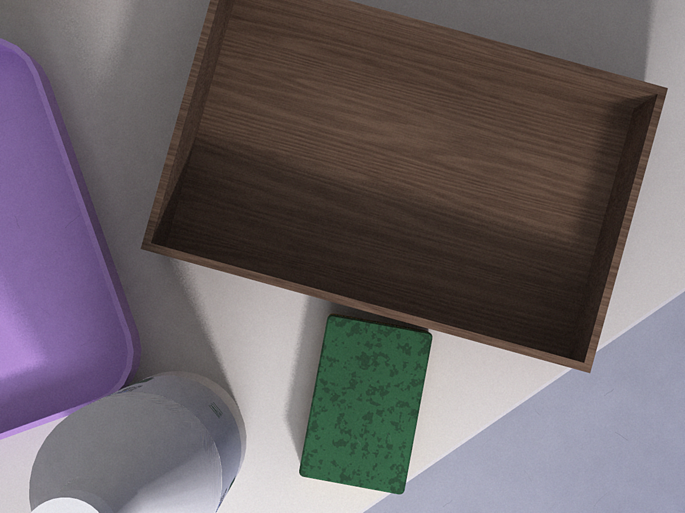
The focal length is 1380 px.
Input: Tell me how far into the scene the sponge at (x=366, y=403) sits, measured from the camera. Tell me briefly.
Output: The sponge at (x=366, y=403) sits 72.3cm from the camera.
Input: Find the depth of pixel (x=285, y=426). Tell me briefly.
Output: Pixel (x=285, y=426) is at a depth of 75.3cm.
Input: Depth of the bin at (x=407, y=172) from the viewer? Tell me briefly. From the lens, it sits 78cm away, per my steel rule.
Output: Relative to the camera, the bin at (x=407, y=172) sits at a depth of 78cm.
